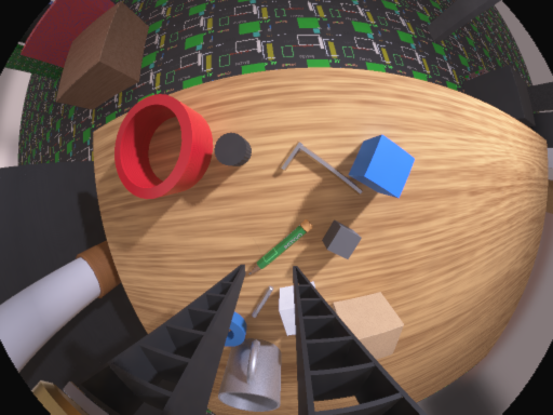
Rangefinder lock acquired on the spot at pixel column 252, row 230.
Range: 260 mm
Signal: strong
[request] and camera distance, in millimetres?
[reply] 260 mm
